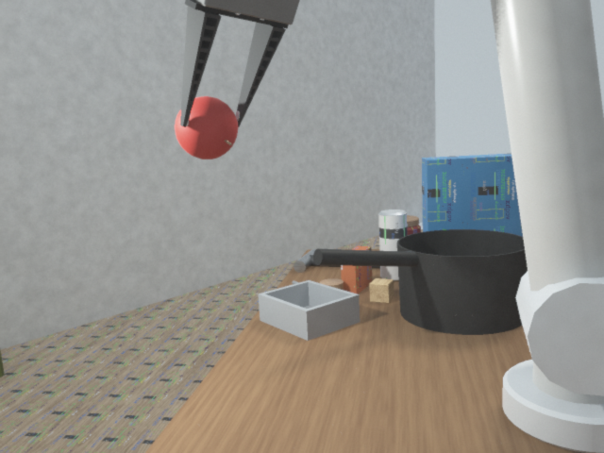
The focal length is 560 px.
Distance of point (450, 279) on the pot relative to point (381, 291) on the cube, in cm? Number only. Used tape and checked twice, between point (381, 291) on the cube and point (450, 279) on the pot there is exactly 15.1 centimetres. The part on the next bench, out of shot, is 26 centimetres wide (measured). 15.1
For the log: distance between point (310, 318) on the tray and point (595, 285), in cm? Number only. 33.5
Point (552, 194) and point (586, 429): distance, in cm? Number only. 17.5
